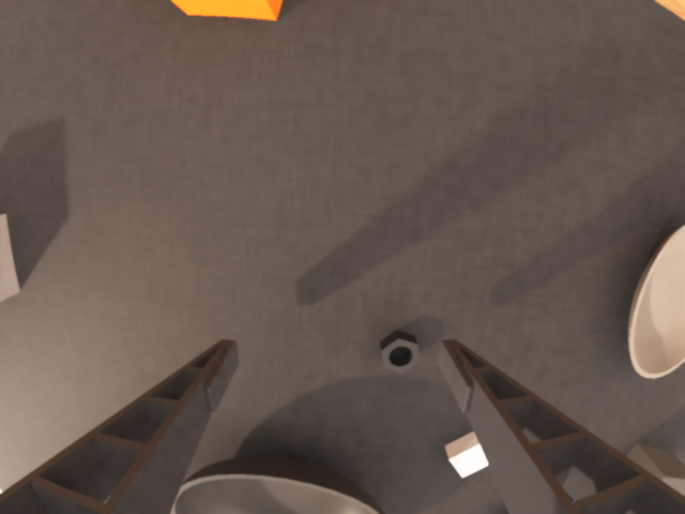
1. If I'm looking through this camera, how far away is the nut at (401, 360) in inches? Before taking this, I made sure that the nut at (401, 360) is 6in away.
The stated value is 6in.
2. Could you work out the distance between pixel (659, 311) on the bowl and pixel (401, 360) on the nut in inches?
It comes to 6.4in.
